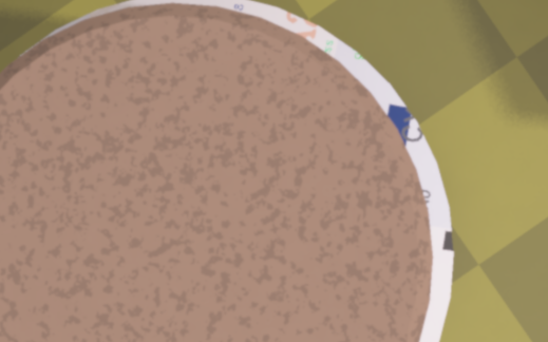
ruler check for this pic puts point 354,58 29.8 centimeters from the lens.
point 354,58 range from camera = 29.8 centimeters.
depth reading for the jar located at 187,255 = 28.1 centimeters.
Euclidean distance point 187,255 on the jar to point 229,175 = 1.3 centimeters.
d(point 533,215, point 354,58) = 11.9 centimeters.
